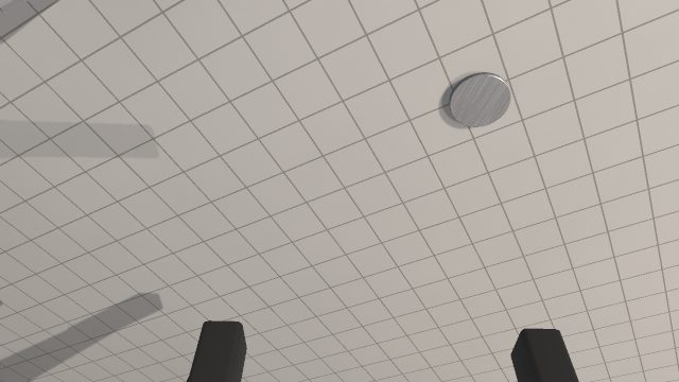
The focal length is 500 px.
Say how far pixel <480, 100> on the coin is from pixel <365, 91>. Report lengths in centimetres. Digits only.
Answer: 3.7
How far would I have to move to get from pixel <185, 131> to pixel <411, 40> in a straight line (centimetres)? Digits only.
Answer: 8.4
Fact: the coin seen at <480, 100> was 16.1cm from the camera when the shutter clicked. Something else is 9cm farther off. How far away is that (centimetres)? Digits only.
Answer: 25.1
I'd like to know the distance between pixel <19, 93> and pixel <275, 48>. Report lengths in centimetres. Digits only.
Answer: 9
